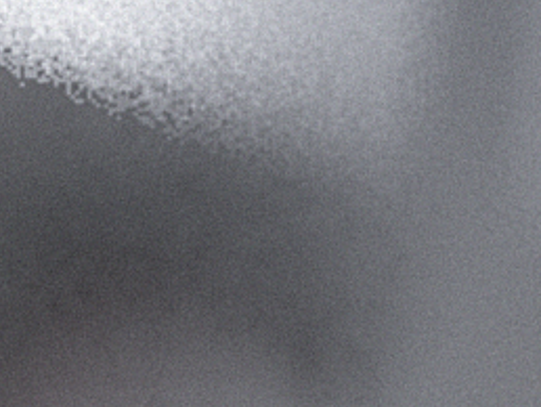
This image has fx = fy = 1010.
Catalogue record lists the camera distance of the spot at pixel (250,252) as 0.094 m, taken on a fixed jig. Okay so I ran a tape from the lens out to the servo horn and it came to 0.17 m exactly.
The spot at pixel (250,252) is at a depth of 0.094 m.
